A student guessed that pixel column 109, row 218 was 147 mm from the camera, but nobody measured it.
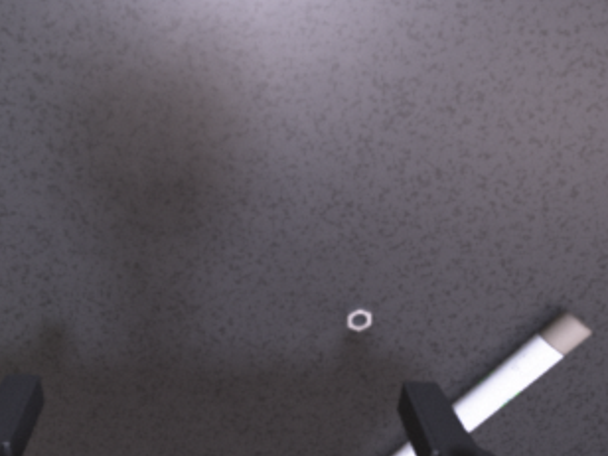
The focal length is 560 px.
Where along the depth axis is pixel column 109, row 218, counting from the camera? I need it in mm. 210
